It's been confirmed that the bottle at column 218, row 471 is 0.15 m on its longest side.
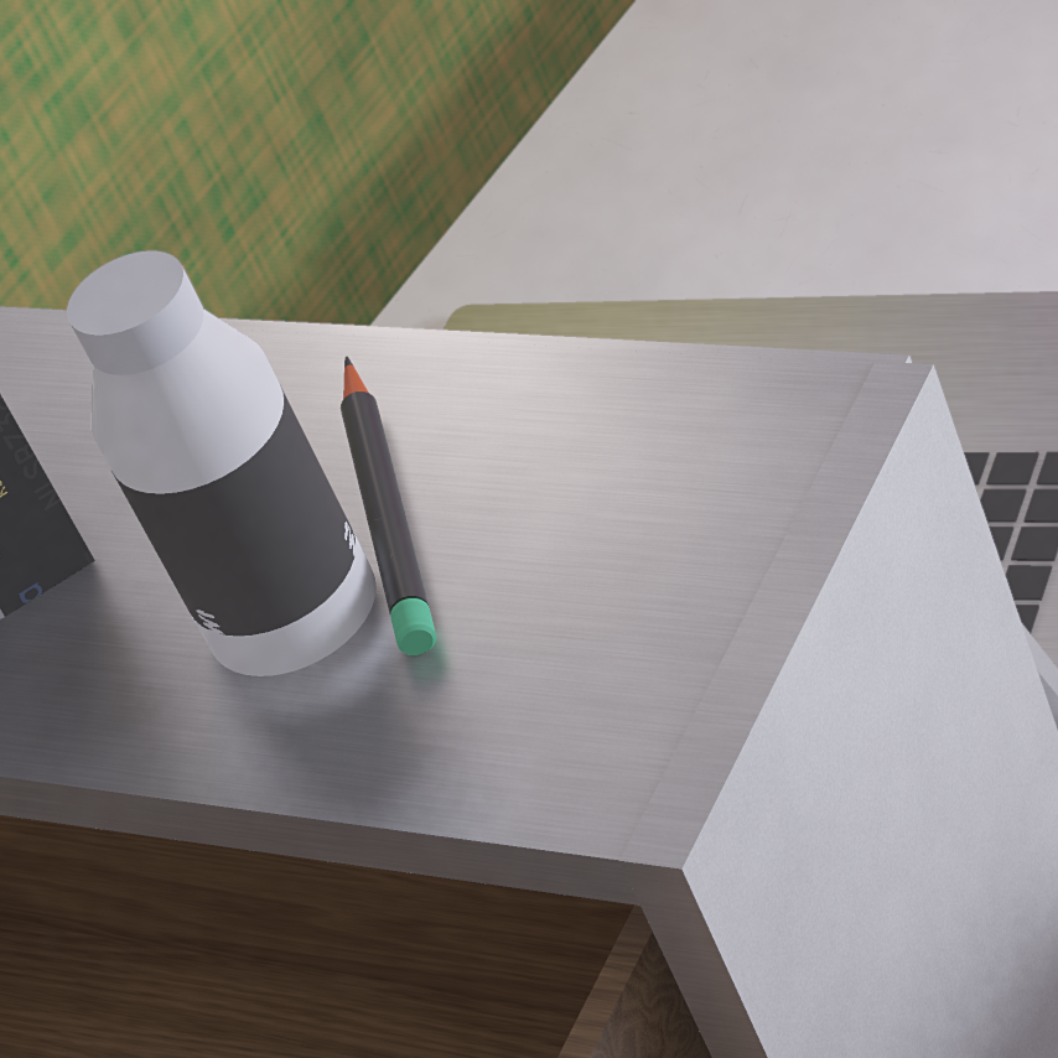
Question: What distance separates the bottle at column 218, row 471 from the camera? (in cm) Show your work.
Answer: True span ≈ 15.0 cm, as given
Endpoints: (109, 262), (316, 661)
Span in pixels = √((316 − 109)² + (661 − 262)²) = 449 px
Focal length ≈ 3630 px
Depth = focal length × true span / span in pixels = 3630 × 15.0 / 449 = 121.3 cm
